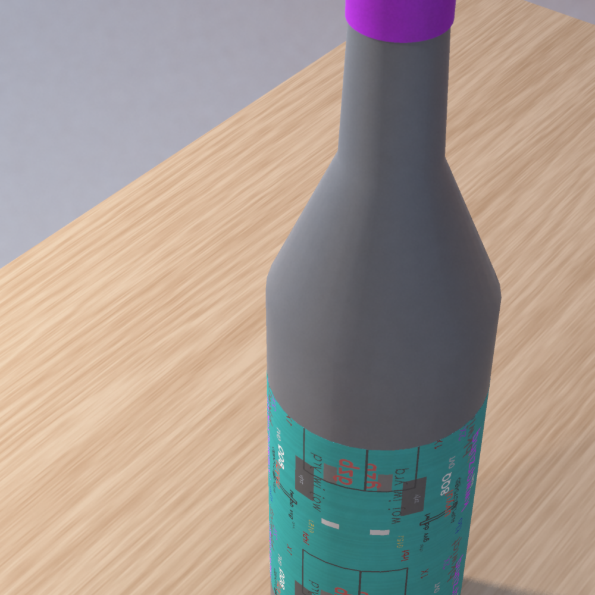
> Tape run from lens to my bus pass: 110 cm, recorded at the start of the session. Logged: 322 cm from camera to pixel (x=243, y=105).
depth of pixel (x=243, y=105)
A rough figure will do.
322 cm
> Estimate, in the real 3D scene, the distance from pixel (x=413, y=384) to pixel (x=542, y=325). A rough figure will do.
38 cm
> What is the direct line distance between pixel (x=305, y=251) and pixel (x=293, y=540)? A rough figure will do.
15 cm
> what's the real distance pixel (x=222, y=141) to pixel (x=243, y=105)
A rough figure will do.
223 cm
